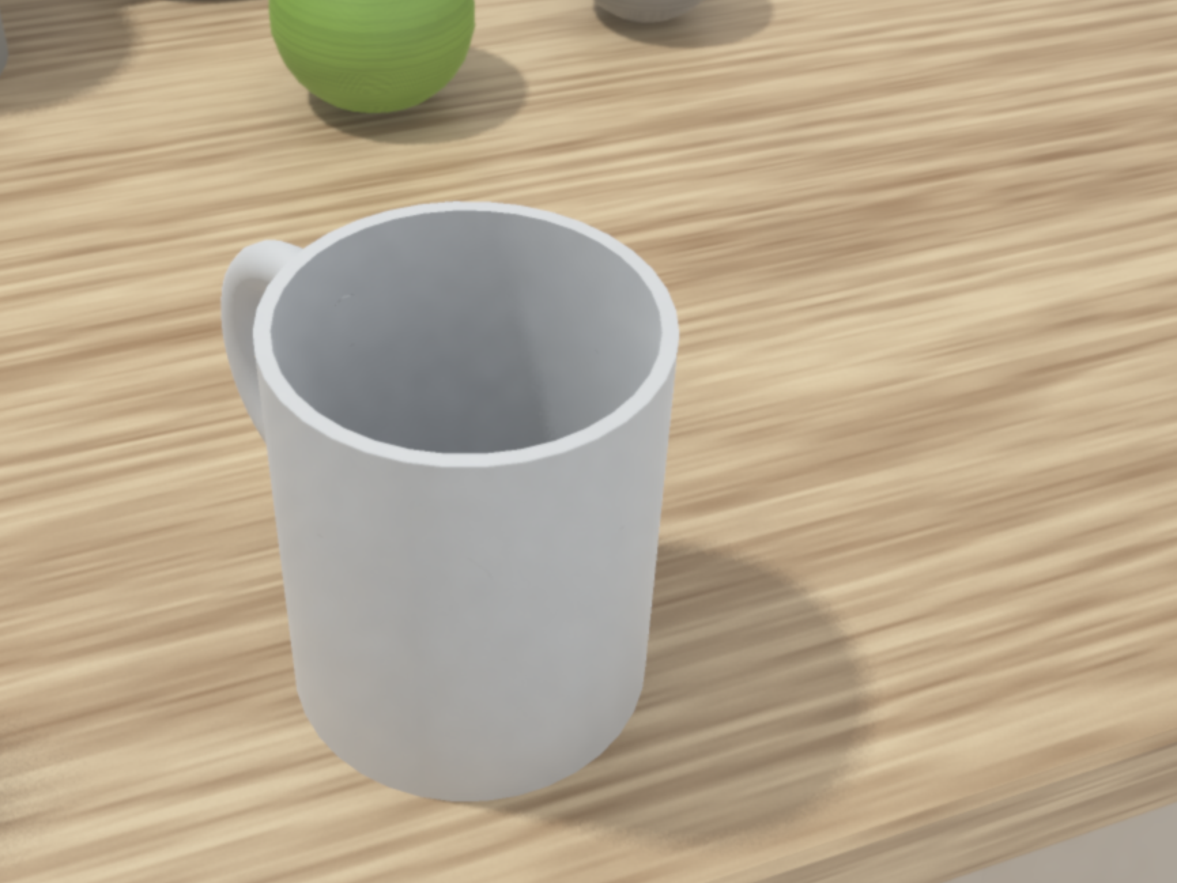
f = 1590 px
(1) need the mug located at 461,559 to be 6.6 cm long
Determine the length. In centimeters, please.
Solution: 11.7
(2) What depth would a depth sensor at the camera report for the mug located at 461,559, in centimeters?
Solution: 26.8
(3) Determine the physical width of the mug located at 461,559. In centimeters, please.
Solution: 7.3
